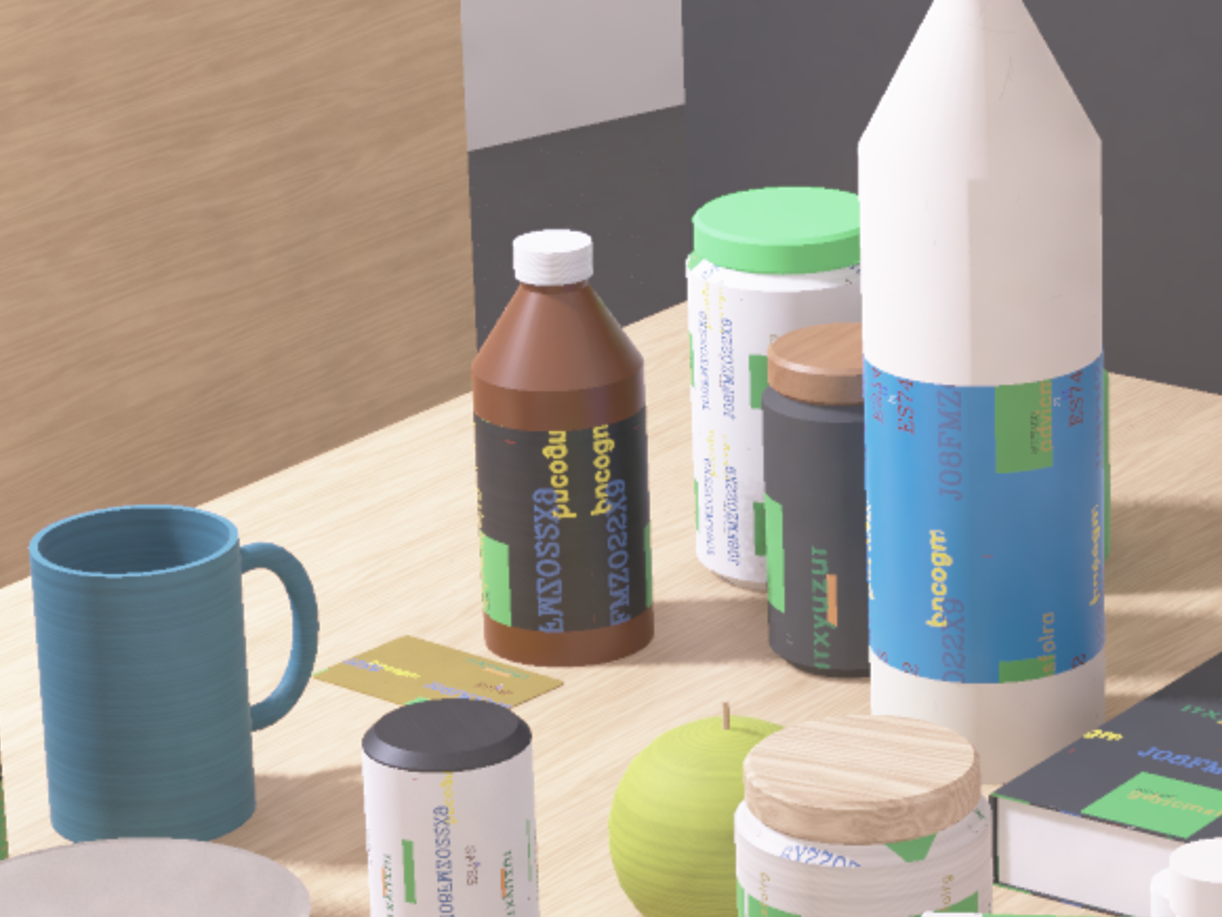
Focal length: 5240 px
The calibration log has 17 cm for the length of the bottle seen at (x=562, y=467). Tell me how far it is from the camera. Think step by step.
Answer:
Real size = 17.0 cm (given)
Endpoints: (552, 230), (570, 665)
Size in pixels = sqrt((570 - 552)^2 + (665 - 230)^2) = 435 px
Distance from the camera = focal length * real size / size in pixels = 5240 * 17.0 / 435 = 204.8 cm
